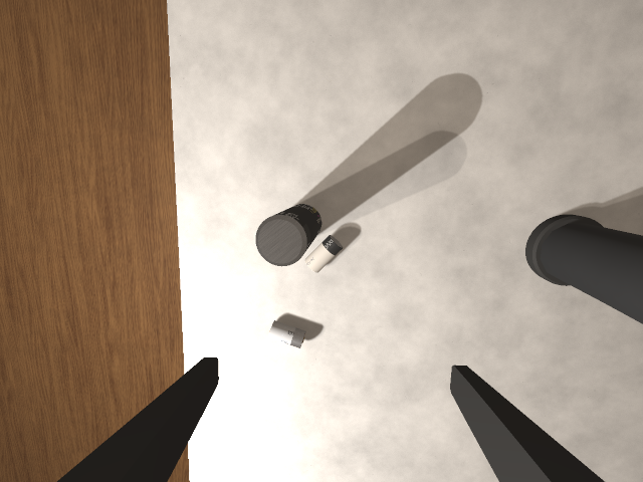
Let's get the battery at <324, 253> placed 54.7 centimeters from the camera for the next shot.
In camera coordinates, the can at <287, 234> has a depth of 30.9 centimeters.
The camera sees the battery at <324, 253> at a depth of 42.1 centimeters.
